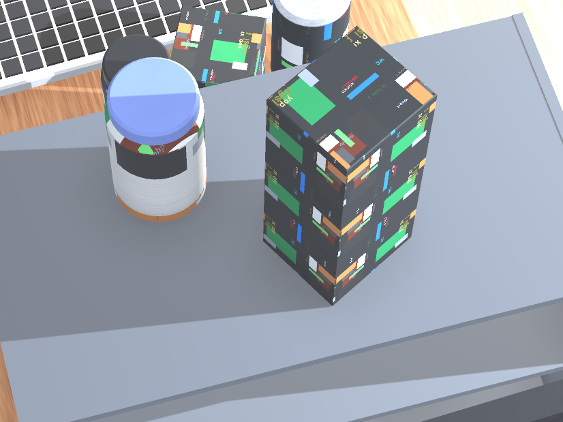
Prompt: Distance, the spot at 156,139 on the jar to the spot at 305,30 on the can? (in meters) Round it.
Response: about 0.4 m

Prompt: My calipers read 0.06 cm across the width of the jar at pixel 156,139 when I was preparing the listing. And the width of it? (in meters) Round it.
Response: 0.06 cm can't be right. It looks like about 0.06 m.

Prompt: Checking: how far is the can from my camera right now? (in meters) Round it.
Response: about 1.53 m

